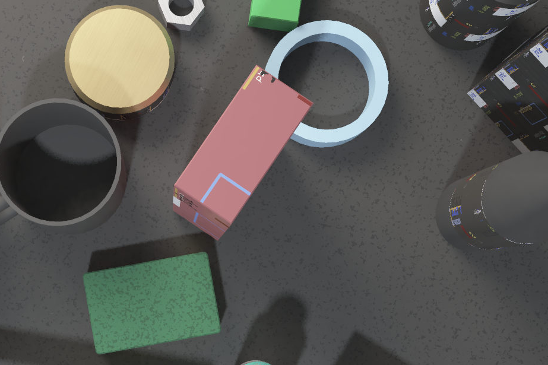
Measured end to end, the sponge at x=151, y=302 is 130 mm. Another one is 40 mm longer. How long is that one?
170 mm
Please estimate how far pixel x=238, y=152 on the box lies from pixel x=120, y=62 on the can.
244 mm
